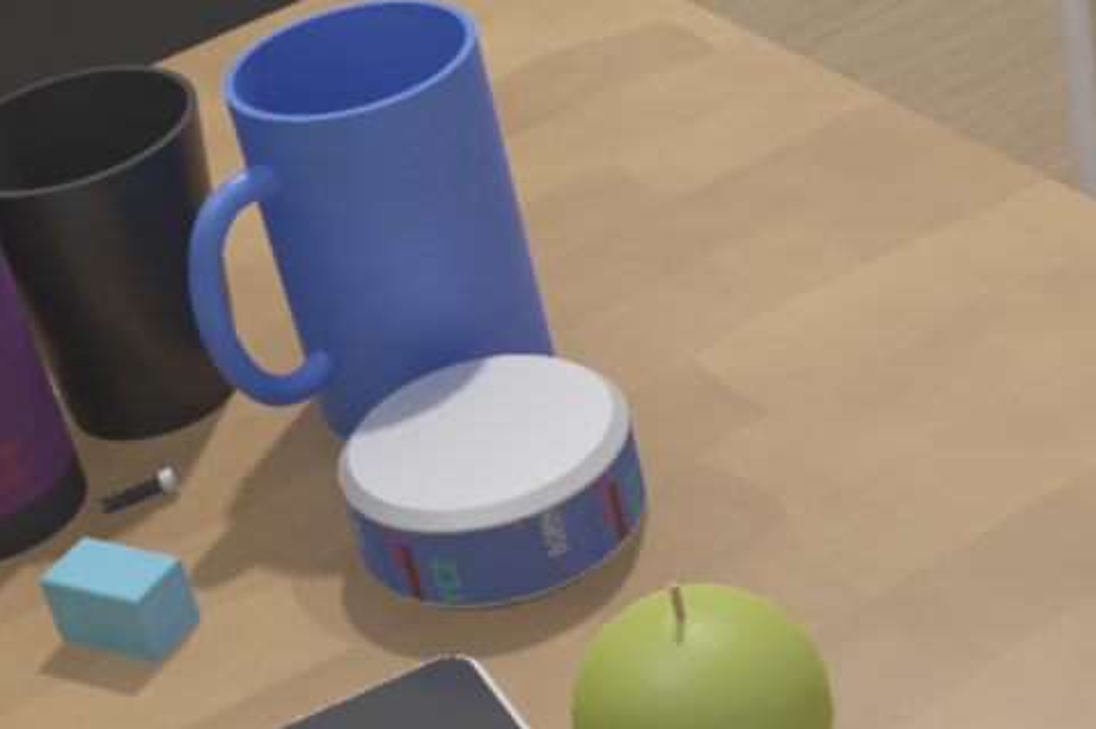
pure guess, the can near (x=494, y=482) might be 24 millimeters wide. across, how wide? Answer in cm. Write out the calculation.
Distance ≈ 76.3 cm
Edges: (349, 515), (635, 451)
Span in pixels = sqrt((635 - 349)^2 + (515 - 451)^2) = 293 px
Focal length ≈ 2730 px
Physical span = distance * span in pixels / focal length = 76.3 * 293 / 2730 = 8.2 cm
